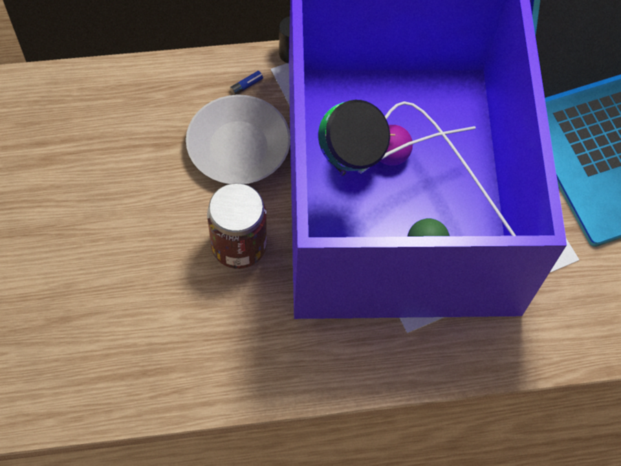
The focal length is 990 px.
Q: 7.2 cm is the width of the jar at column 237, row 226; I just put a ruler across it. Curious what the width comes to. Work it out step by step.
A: Physical size ≈ 7.2 cm (as stated)
There's nothing to calculate: the width is 7.2 cm.
